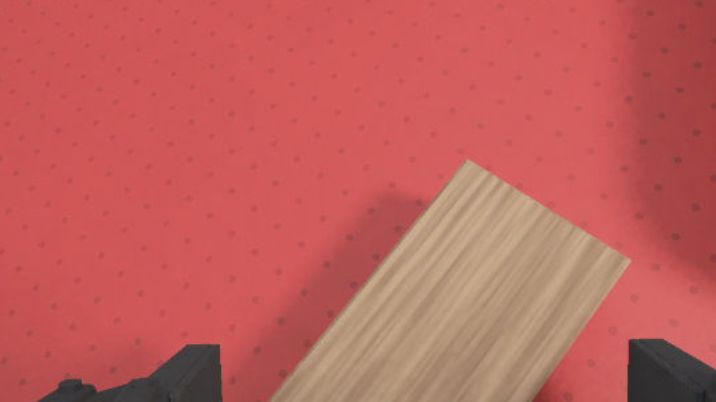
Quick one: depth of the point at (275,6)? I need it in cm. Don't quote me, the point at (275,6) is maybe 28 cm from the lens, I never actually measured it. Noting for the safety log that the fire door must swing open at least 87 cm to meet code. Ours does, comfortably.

about 28.4 cm

